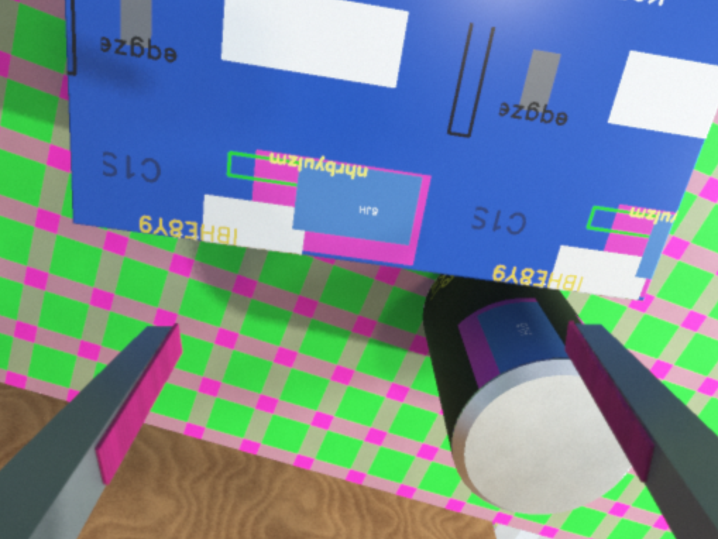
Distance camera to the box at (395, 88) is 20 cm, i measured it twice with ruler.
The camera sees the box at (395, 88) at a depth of 20 cm.
